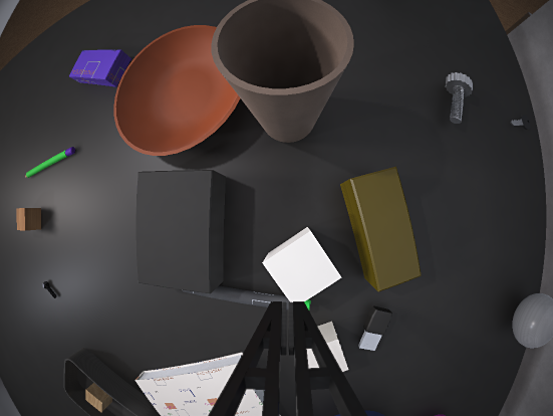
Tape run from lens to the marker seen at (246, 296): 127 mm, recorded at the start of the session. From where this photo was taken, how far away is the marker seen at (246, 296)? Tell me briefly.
Based on your figure, 127 mm.

